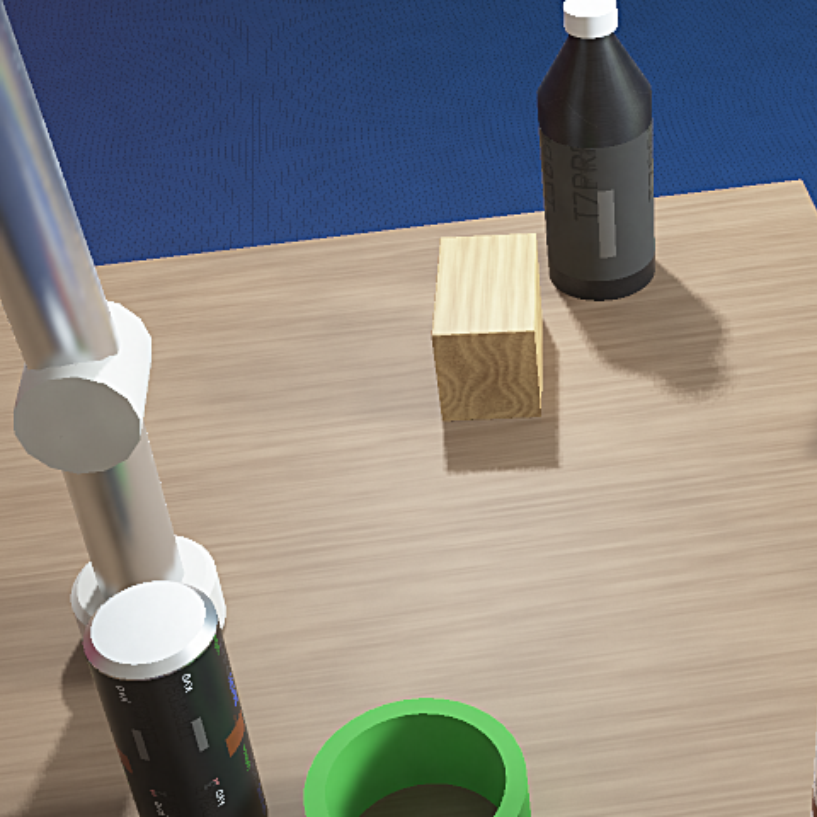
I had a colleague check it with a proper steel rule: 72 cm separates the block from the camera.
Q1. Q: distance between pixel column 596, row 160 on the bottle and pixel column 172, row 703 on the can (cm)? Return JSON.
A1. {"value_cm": 35}

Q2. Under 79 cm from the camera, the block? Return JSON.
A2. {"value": true}

